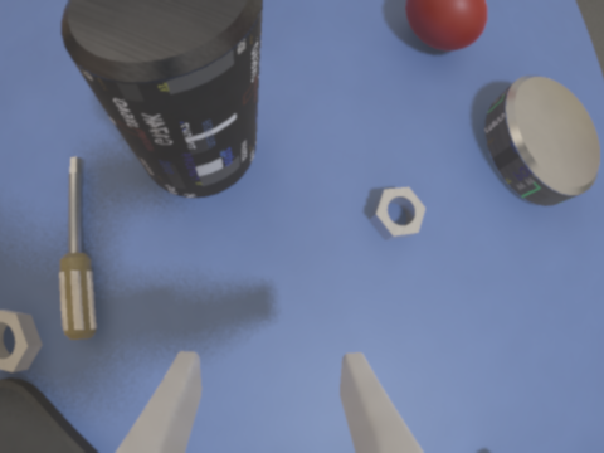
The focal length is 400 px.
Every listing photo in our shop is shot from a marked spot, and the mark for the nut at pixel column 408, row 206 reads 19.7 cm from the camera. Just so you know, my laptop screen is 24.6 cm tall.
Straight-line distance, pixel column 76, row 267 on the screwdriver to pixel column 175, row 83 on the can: 11.2 cm.
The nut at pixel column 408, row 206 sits 19.7 cm from the camera.
